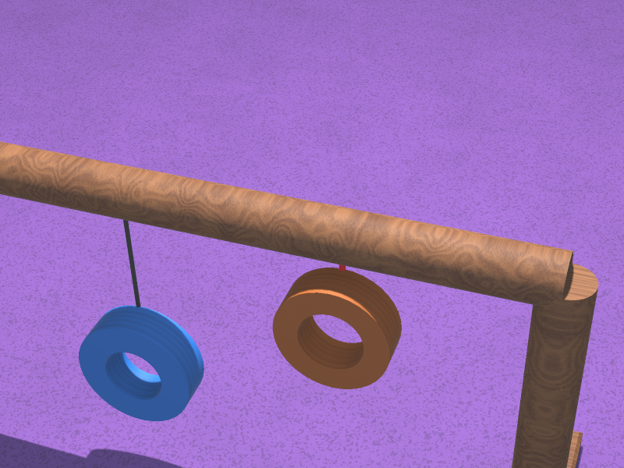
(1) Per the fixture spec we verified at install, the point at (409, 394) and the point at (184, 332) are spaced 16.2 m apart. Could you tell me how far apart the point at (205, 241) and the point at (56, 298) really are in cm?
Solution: approx. 11.3 cm
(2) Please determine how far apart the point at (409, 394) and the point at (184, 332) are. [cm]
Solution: I think there's been a mix-up: it looks like 16.2 cm, not 16.2 m.
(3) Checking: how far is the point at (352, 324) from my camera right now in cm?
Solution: approx. 48.2 cm
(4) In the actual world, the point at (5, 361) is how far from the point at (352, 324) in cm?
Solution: approx. 28.8 cm
